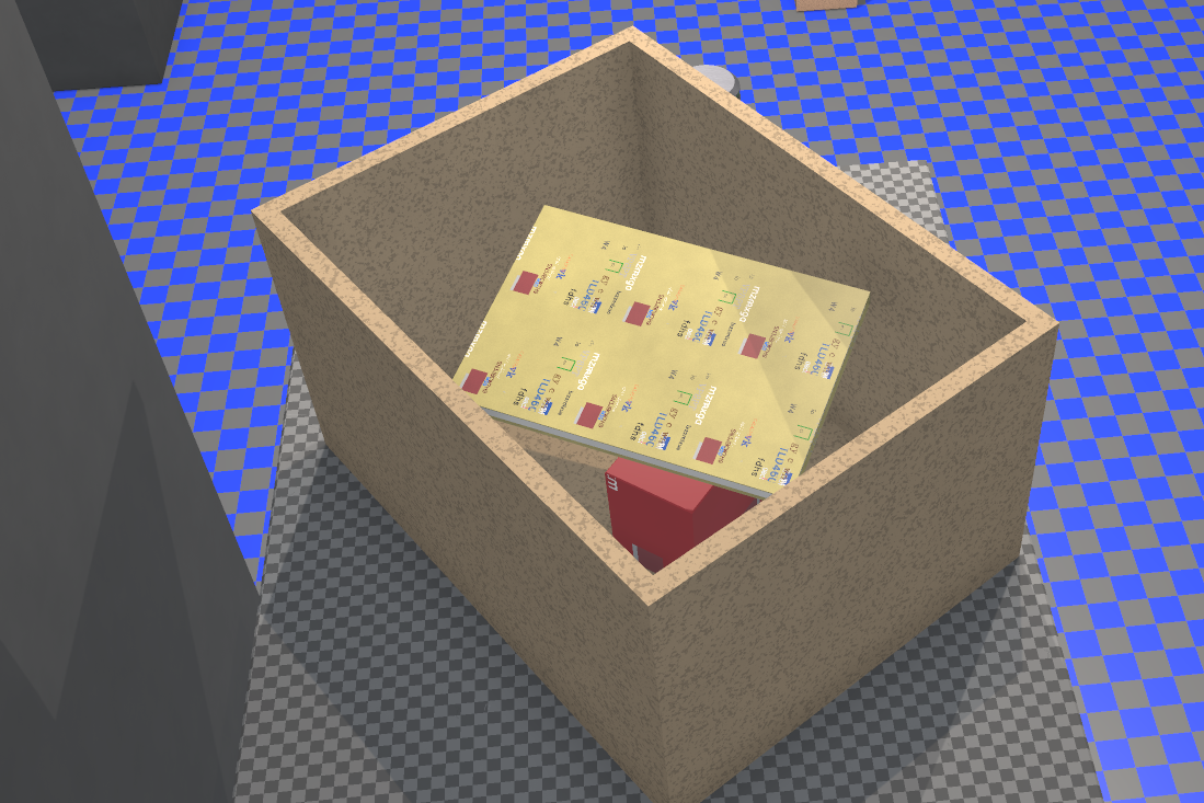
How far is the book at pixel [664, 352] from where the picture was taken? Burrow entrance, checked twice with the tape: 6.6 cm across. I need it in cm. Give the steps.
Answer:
Real size: about 22.6 cm
Edge pixels: (494, 299), (832, 400)
Size in the image = sqrt((832 - 494)^2 + (400 - 299)^2) = 353 px
Focal length: about 1600 px
Depth = focal length * real size / size in the image = 1600 * 22.6 / 353 = 102.4 cm
